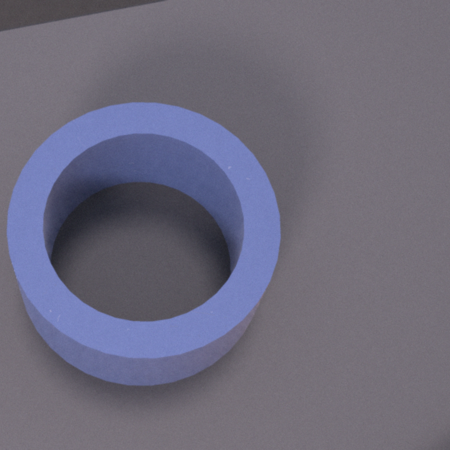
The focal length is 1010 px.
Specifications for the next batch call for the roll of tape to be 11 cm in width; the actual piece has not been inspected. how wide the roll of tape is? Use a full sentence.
Edge to edge, the roll of tape spans 10.2 cm.
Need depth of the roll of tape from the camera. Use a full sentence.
The distance between the lens and the roll of tape is 41.4 cm.
